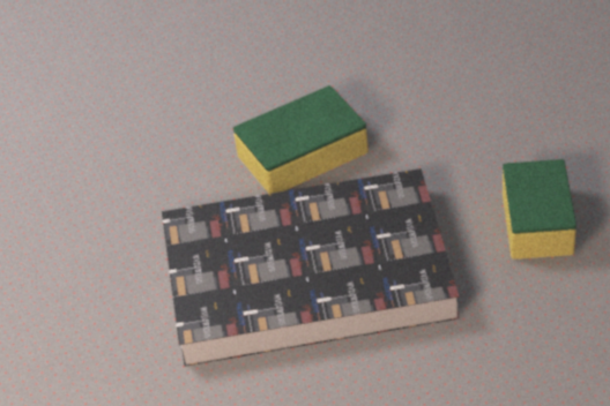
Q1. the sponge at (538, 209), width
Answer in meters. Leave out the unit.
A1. 0.06

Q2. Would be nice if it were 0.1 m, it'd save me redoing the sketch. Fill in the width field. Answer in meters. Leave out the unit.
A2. 0.06

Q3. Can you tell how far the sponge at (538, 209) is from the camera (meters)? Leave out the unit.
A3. 1.36

